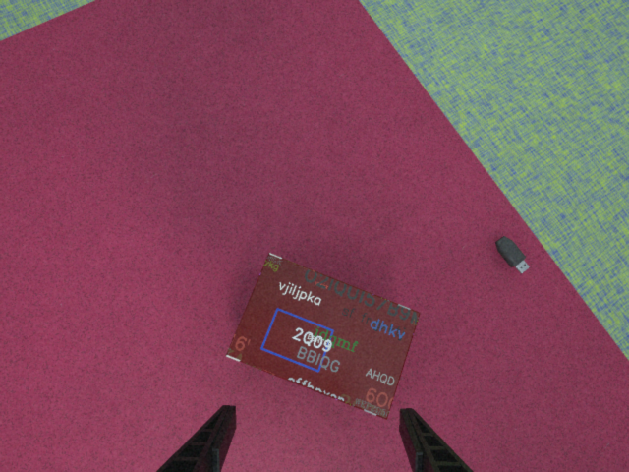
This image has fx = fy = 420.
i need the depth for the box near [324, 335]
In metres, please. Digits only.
0.22

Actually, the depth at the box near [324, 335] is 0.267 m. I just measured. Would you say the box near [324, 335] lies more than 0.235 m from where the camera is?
yes

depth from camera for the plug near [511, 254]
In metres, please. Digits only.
0.353

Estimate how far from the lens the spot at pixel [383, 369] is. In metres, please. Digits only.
0.266

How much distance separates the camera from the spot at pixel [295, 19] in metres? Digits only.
0.398

